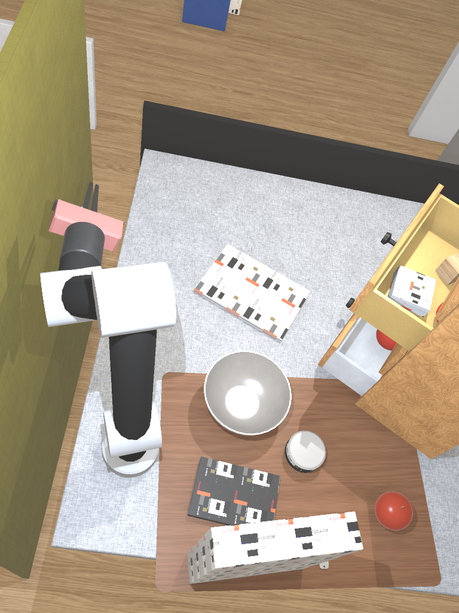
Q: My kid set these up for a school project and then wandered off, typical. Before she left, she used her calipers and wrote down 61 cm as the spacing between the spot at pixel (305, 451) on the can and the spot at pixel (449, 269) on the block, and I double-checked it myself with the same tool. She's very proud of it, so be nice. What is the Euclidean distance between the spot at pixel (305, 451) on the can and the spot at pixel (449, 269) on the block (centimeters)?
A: 61 cm
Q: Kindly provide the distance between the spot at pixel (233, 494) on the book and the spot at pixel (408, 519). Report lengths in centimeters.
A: 44.8 cm
